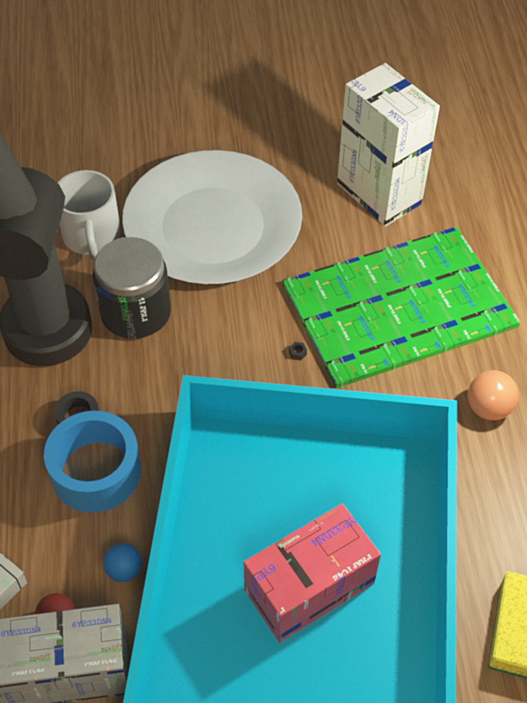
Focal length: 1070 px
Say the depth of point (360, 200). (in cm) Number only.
141.6

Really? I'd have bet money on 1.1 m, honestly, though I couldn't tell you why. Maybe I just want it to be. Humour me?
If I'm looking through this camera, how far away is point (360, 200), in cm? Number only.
141.6

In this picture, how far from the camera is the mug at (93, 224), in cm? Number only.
132.6

